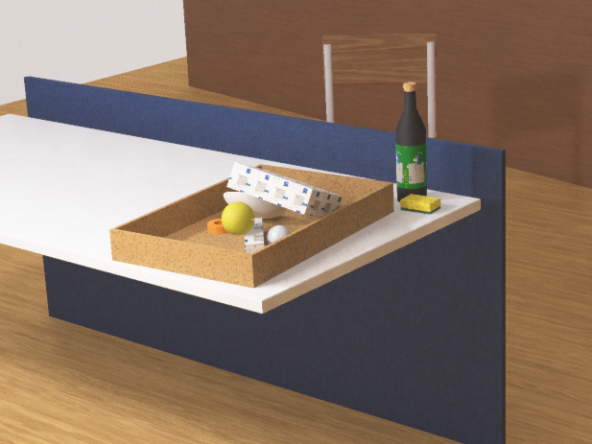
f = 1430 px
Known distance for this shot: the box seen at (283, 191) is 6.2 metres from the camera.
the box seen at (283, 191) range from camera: 6.2 metres
